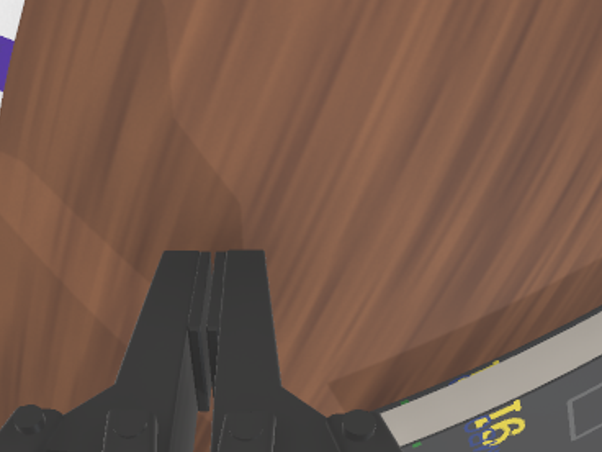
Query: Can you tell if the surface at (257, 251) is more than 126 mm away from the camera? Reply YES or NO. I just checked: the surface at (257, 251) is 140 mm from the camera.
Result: YES
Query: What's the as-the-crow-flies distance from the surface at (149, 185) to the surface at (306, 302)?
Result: About 60 mm
